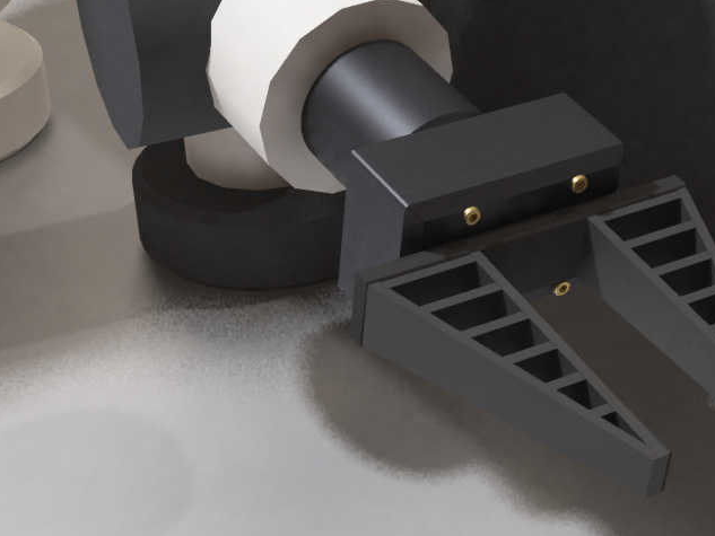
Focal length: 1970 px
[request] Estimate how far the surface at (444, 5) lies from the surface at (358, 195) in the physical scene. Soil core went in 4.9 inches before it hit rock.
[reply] ~15.4 inches
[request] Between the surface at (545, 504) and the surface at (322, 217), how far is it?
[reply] ~6.7 inches
